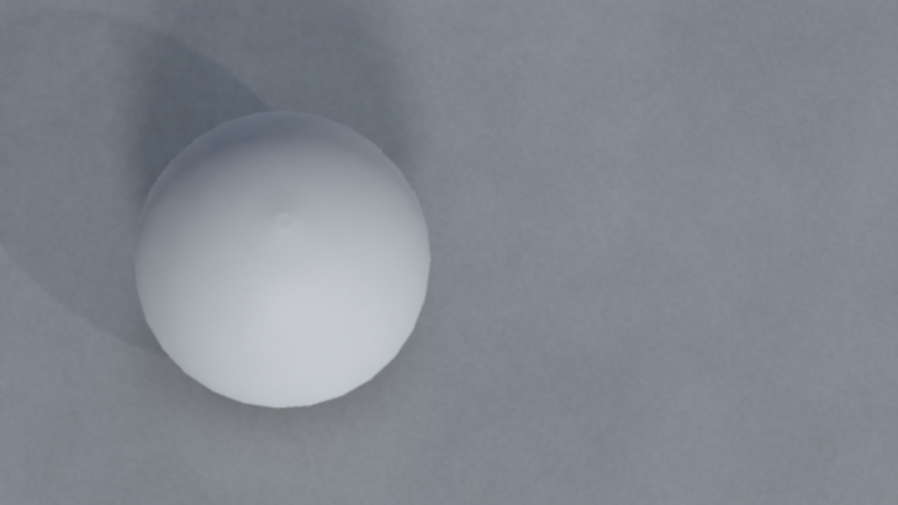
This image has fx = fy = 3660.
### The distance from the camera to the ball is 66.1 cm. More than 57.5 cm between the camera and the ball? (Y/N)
Y.

